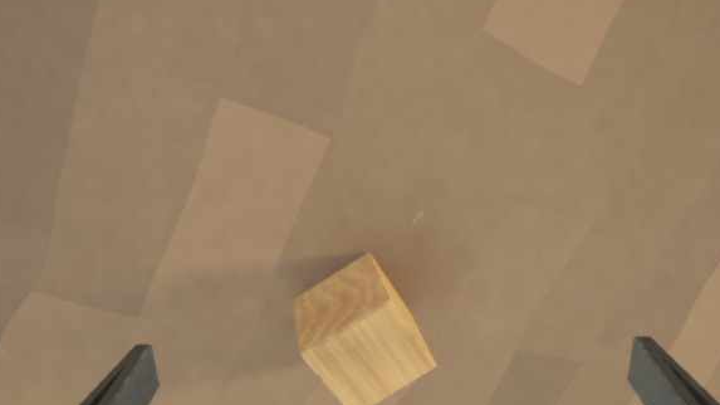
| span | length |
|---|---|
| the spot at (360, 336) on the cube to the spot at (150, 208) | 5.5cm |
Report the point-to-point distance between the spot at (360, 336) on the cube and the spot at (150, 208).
5.5cm
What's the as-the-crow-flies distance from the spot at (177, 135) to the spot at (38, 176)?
3cm
